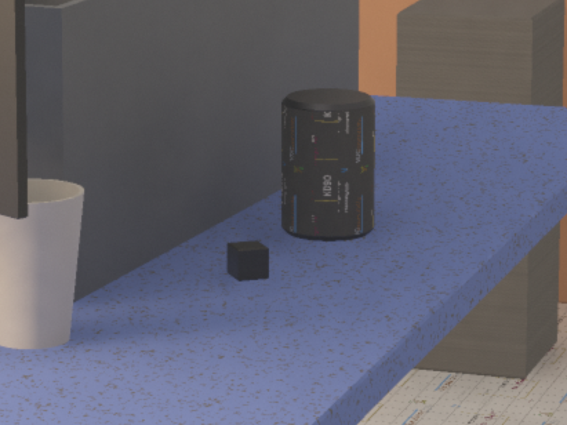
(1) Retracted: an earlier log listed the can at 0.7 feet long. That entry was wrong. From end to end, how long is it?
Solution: About 0.4 feet.
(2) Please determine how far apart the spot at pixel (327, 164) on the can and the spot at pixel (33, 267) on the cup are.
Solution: About 1.2 feet.
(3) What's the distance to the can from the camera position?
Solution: About 7.7 feet.
